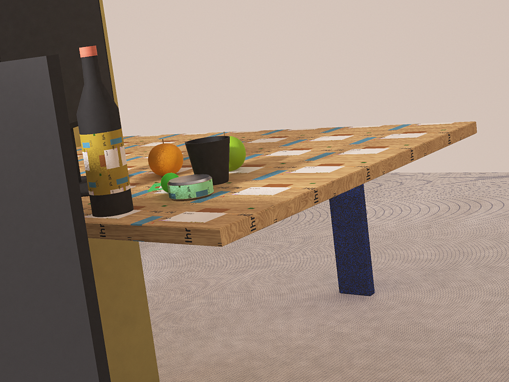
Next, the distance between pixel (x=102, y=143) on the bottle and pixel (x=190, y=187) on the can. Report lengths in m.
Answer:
approximately 0.18 metres
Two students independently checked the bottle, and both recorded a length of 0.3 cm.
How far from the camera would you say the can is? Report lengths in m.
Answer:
approximately 1.57 metres
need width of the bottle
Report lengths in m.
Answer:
approximately 0.07 metres
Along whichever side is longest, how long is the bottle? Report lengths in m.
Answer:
About 0.3 metres, going by the photo. Is 0.3 cm a typo?
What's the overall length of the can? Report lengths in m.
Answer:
approximately 0.08 metres
